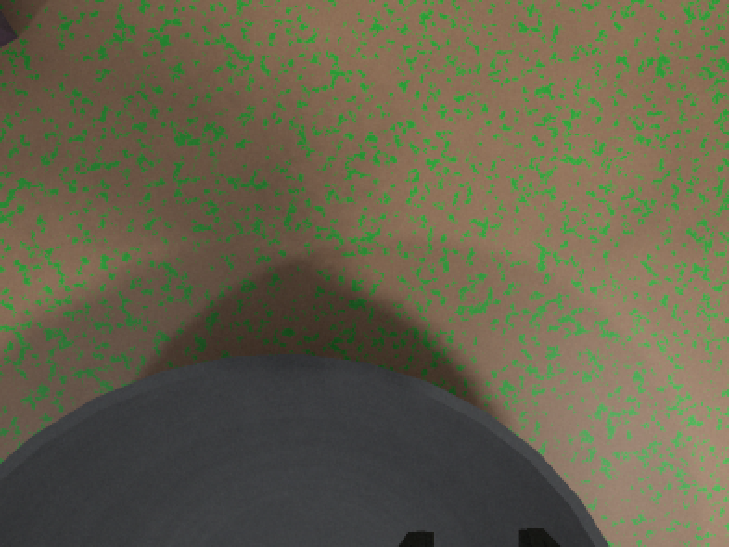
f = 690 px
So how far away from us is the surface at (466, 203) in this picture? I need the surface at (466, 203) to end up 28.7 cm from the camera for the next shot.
22 cm

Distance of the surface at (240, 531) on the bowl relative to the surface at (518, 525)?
8.6 cm

